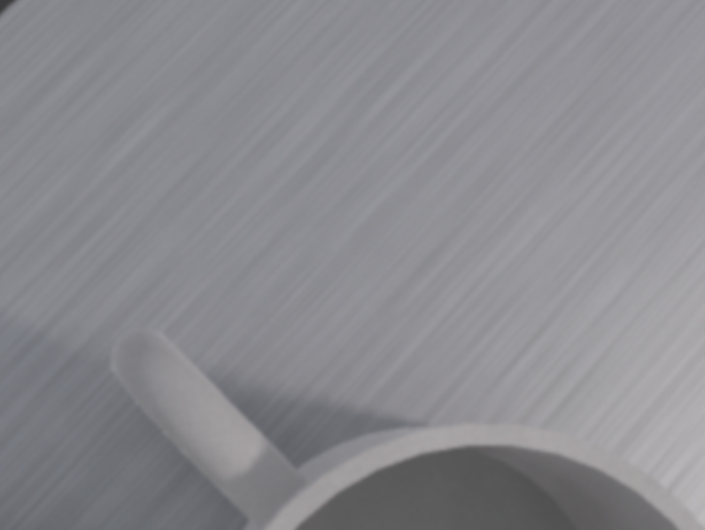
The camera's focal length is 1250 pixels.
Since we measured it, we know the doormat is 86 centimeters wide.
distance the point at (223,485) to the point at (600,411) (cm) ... 10.3
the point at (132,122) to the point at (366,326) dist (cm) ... 6.2
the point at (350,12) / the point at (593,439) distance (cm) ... 10.2
